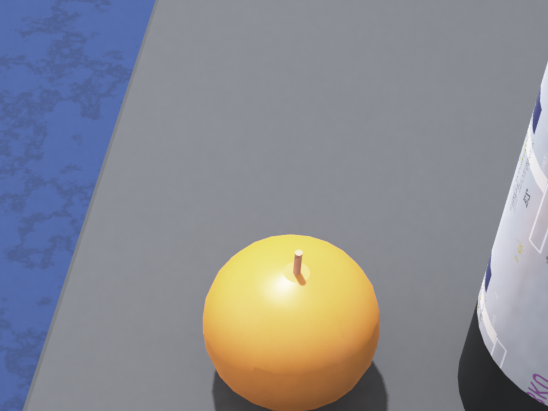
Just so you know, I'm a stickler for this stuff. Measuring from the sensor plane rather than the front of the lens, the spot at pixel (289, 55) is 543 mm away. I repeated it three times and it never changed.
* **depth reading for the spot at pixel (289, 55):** 543 mm
